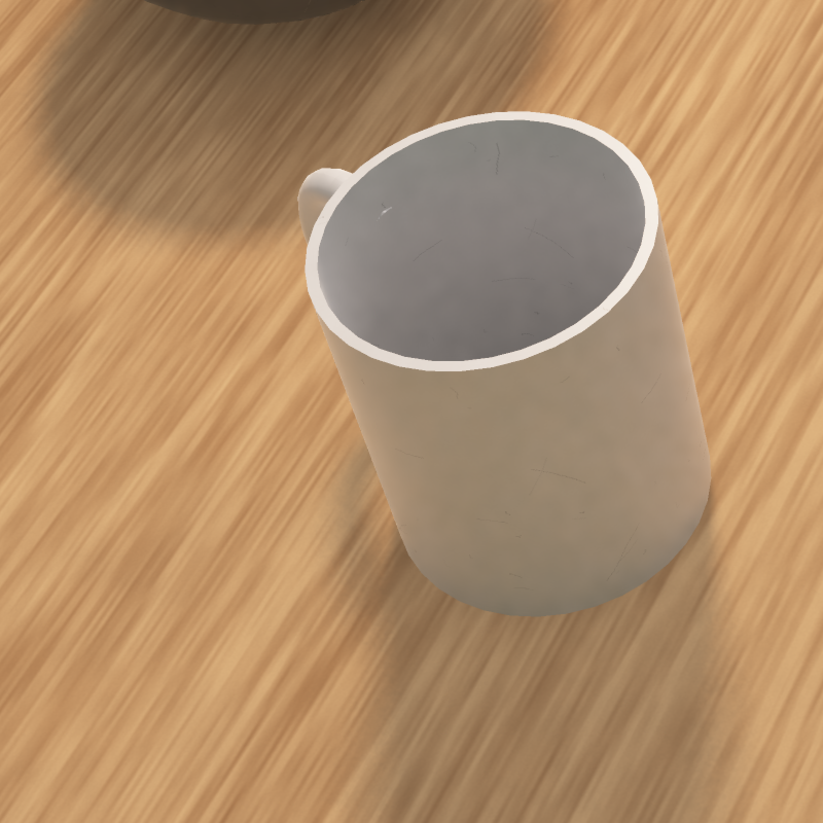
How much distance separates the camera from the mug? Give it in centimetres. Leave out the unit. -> 52.4
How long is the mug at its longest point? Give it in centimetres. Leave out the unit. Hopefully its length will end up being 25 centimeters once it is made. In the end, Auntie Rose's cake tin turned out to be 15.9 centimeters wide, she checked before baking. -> 12.6
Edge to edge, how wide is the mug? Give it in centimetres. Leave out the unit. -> 8.1
